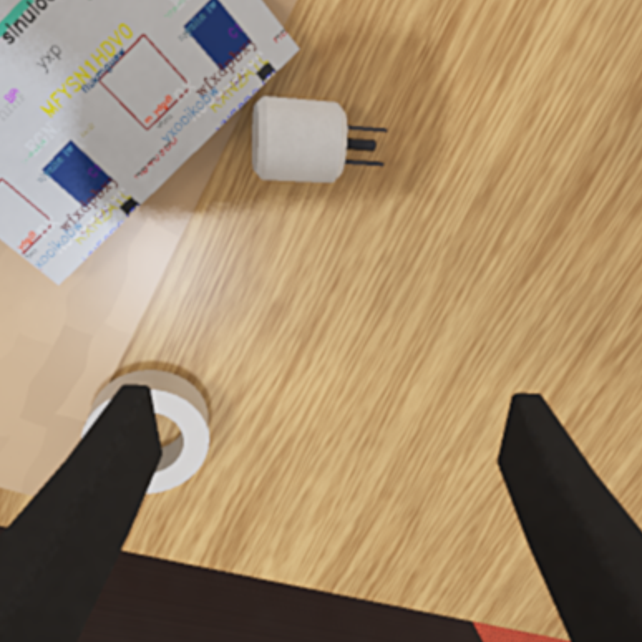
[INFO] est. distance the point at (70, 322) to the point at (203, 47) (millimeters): 124
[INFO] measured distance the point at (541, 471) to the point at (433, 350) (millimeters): 179
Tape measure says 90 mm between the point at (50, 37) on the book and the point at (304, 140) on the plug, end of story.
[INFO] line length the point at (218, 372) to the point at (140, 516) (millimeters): 89
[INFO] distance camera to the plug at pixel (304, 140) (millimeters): 189
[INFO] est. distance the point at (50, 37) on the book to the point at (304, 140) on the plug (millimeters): 90
